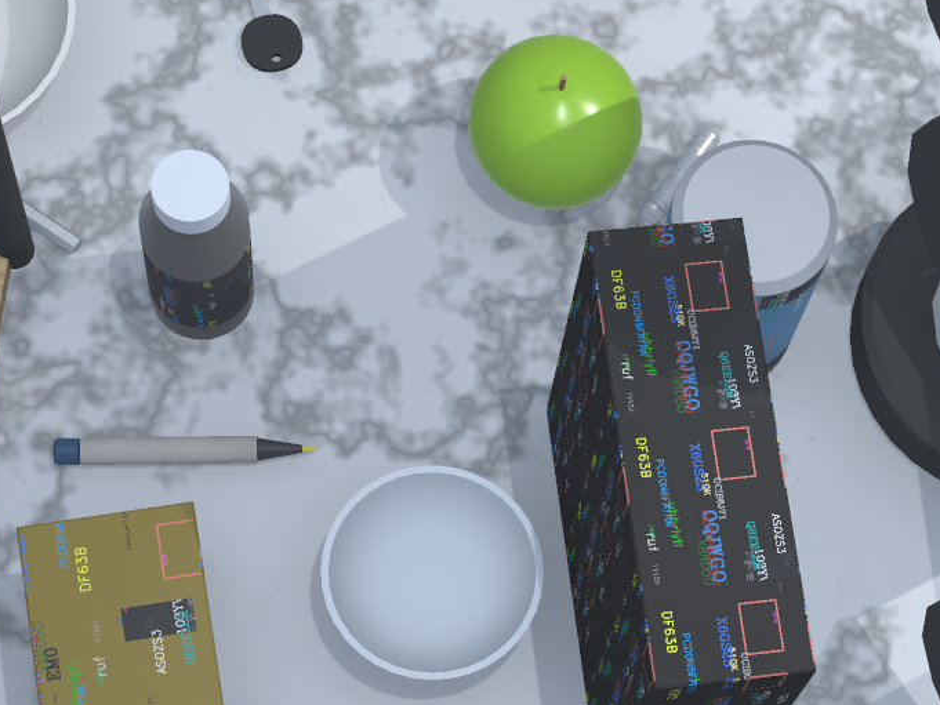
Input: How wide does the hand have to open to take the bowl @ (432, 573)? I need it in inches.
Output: 3.5
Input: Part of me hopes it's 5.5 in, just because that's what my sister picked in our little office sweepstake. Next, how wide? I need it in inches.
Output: 3.5
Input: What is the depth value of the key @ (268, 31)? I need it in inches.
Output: 48.4
